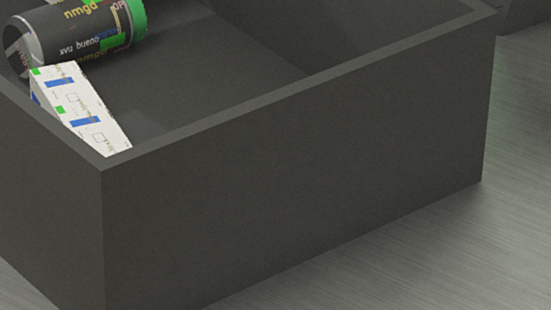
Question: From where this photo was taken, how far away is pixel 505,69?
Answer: about 6.2 feet

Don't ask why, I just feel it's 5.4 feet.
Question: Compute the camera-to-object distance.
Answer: about 6.2 feet

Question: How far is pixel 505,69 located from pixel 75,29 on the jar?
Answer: about 1.4 feet

